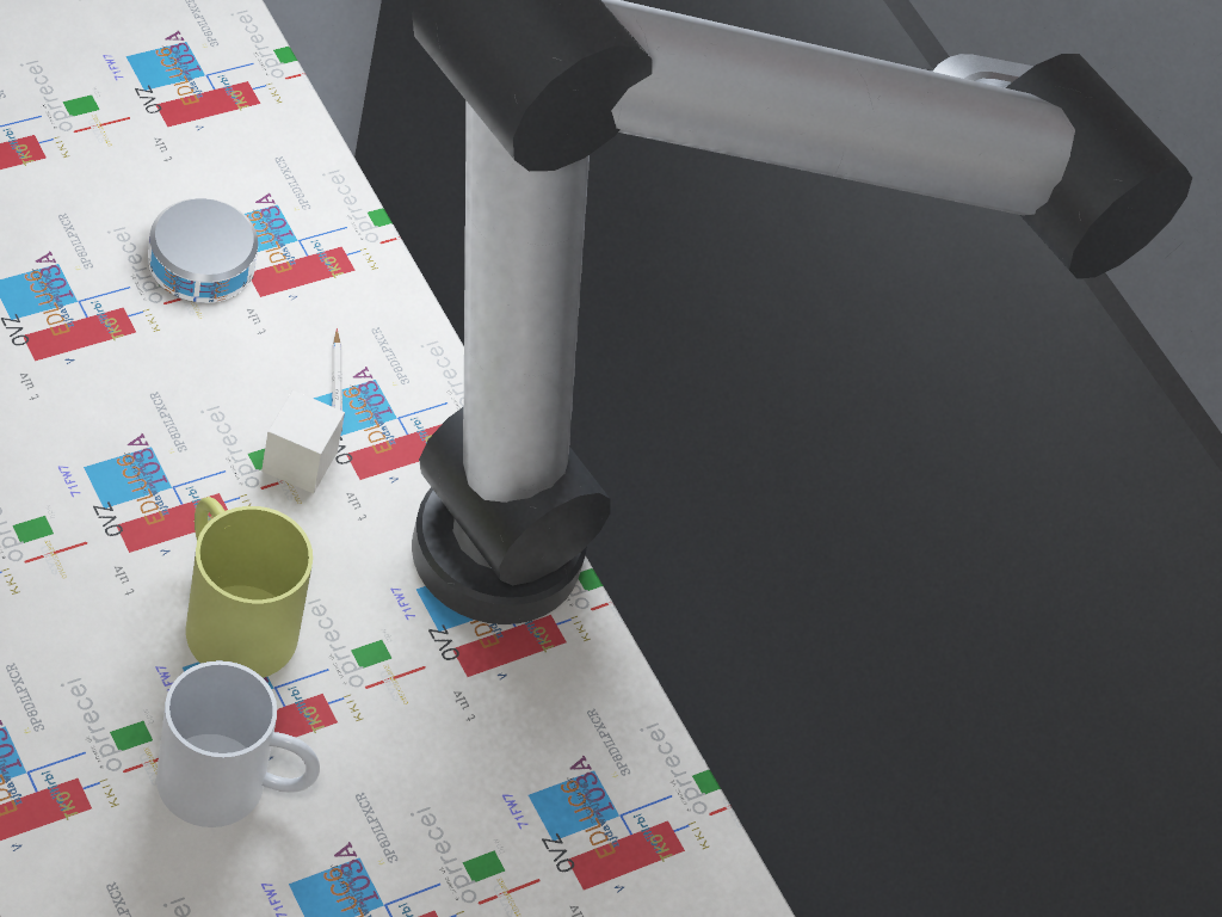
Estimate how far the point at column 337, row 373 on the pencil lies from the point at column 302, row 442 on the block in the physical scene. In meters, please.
0.12

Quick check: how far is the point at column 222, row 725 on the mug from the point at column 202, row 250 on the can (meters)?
0.42

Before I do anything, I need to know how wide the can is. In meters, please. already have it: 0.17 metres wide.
0.17

